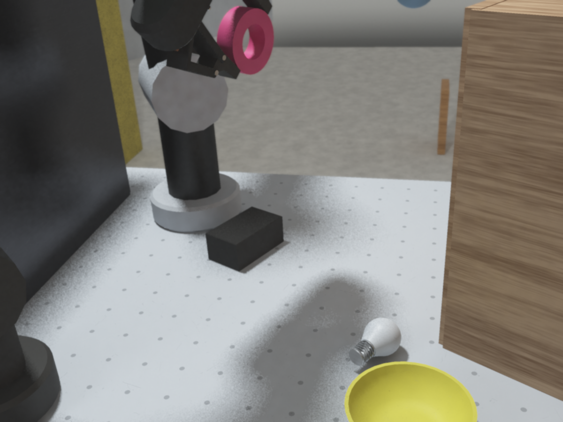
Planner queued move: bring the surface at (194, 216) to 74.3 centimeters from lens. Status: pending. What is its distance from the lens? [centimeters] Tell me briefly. Its depth is about 77.1 centimeters.
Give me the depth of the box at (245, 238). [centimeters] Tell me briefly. Approximately 69.2 centimeters.
